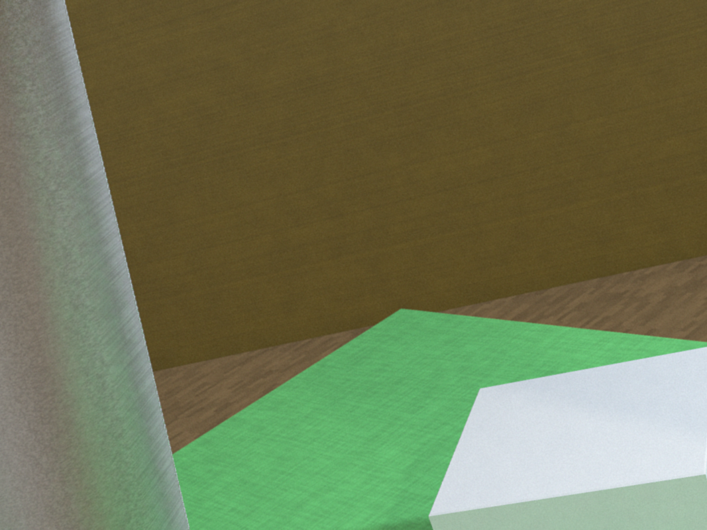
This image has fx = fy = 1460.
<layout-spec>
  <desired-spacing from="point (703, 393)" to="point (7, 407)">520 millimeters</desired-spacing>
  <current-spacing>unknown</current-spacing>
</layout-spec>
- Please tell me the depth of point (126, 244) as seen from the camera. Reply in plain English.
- Maybe 3889 millimeters.
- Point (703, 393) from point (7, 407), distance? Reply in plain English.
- They're about 509 millimeters apart.
